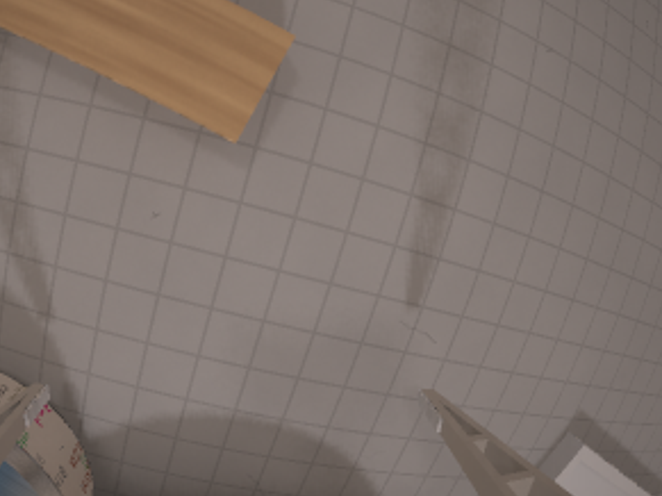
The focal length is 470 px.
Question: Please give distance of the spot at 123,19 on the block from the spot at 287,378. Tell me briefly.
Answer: I'd say 11.6 centimeters.

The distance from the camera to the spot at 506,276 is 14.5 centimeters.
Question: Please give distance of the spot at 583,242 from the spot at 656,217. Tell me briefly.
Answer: Straight line: 4.5 centimeters.

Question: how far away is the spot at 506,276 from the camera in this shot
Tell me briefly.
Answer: 14.5 centimeters, as you mentioned.

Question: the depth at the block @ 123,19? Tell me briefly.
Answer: 8.9 centimeters from the camera.

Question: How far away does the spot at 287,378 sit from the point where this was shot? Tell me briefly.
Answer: 13.5 centimeters from the camera.

